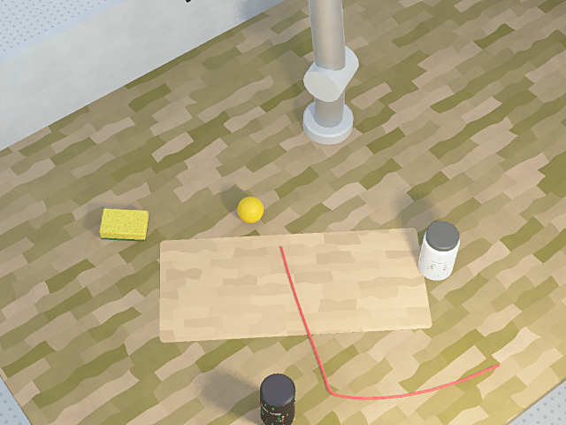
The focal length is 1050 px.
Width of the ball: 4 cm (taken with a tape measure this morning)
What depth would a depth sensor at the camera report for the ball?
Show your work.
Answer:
Actual size = 4.0 cm (as stated)
Endpoints: (241, 200), (259, 218)
Apparent size = √((259 − 241)² + (218 − 200)²) = 25 px
Depth = focal length × actual size ÷ apparent size = 1050 × 4.0 ÷ 25 = 168.0 cm
